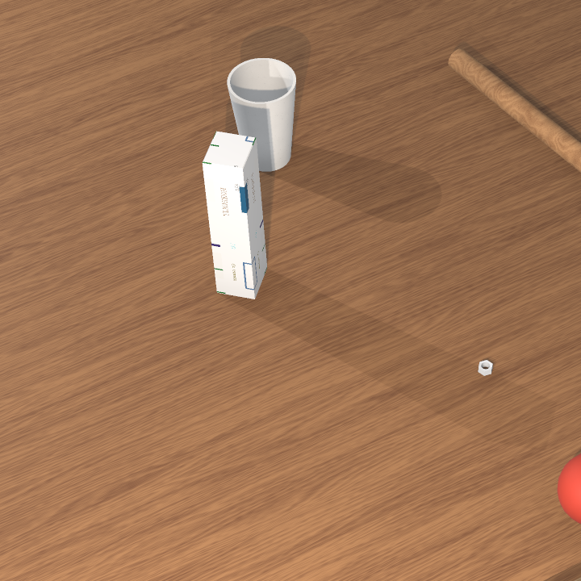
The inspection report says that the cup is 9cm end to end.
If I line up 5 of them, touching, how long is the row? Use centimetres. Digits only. 45
